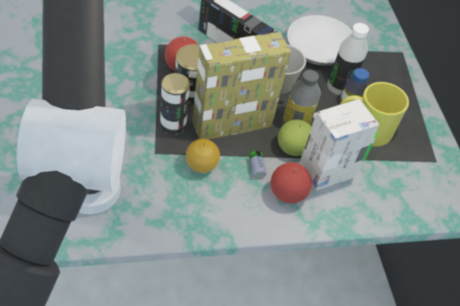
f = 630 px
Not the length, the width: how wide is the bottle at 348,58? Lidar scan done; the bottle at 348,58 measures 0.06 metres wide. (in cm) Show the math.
True span ~ 6.0 cm (from the question)
Answer: 6.0 cm
